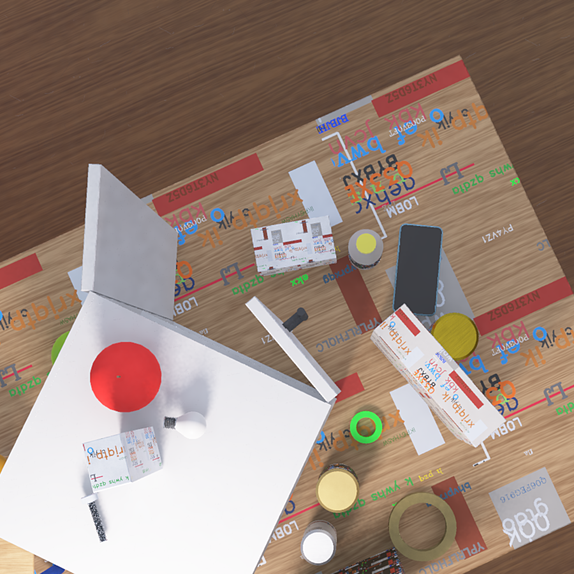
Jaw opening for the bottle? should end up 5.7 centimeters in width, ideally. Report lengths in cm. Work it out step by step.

Distance ≈ 185.1 cm
Edges: (348, 249), (382, 249)
Apparent size = 382 - 348 = 34 px
Focal length ≈ 1210 px
Physical size = distance · apparent size / focal length = 185.1 · 34 / 1210 = 5.2 cm
